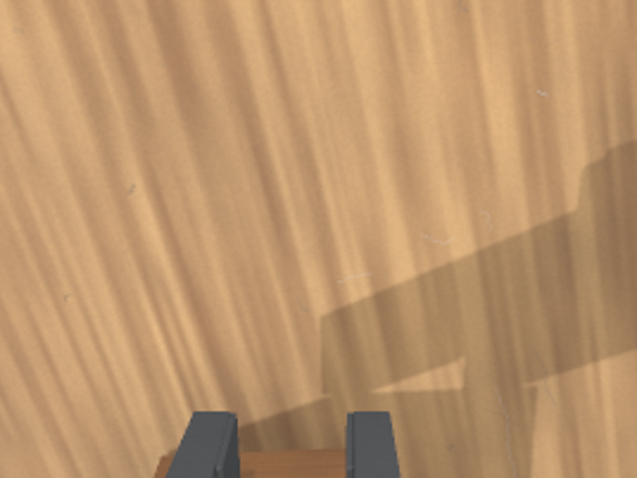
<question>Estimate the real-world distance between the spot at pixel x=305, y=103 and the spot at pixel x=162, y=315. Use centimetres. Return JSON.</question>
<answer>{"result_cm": 5.9}</answer>
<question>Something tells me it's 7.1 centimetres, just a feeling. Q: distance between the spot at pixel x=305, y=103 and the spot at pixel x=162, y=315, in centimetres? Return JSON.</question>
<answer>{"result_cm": 5.9}</answer>
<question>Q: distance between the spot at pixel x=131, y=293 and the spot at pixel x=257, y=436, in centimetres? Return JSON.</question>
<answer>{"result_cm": 4.7}</answer>
